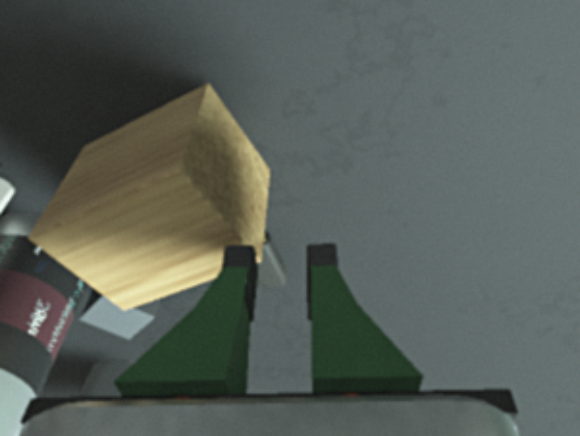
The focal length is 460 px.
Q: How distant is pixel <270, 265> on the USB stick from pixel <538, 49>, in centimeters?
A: 14.4 centimetres
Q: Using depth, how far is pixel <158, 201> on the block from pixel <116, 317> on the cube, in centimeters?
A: 11.2 centimetres
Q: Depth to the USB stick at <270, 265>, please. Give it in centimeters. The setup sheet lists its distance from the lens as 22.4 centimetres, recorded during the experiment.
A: 22.4 centimetres
